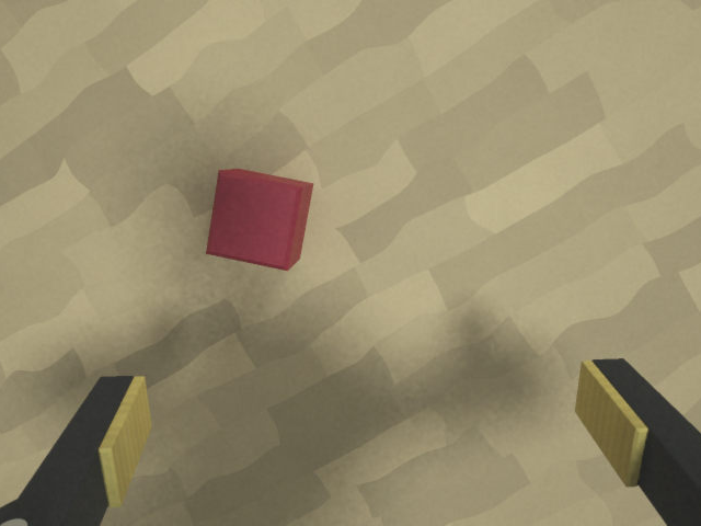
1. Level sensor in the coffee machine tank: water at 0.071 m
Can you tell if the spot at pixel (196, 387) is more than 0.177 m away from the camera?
Yes
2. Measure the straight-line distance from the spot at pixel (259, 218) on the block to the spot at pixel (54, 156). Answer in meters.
Approx. 0.09 m
